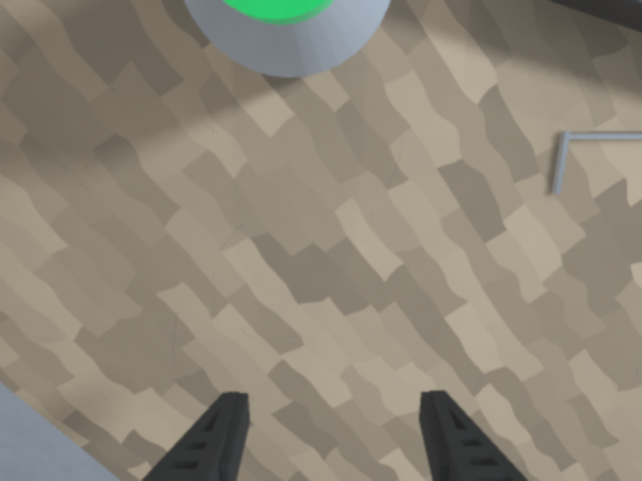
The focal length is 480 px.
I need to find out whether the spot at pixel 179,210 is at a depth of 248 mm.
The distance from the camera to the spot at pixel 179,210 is 206 mm.
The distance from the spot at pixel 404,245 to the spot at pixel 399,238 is 4 mm.
